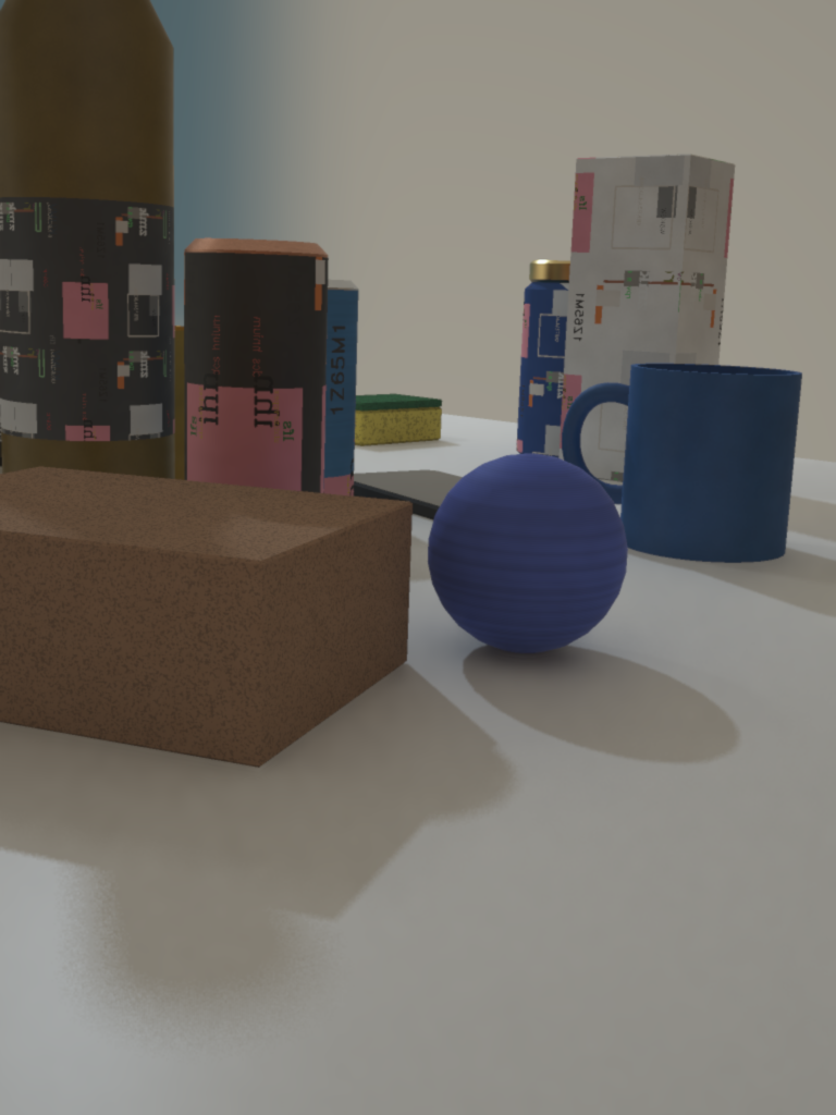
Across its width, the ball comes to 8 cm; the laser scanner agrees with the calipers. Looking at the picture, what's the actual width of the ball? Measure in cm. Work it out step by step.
True size ≈ 8.0 cm, as given
So the width is 8.0 cm.
